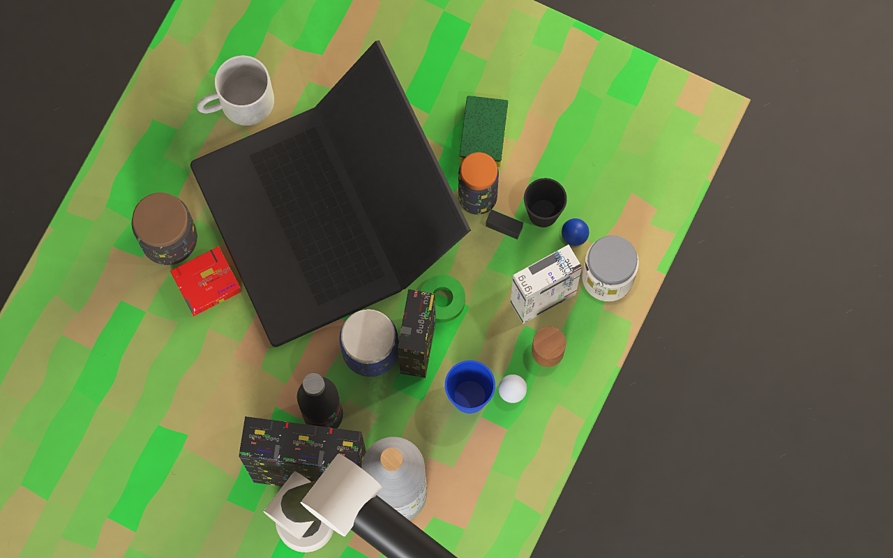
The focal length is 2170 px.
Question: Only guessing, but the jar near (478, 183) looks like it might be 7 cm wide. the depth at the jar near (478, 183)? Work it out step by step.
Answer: Real span ≈ 5.9 cm
Edge pixels: (458, 183), (497, 183)
Span in the image = 497 − 458 = 39 px
Depth = focal length × real span / span in the image = 2170 × 5.9 / 39 = 328.3 cm
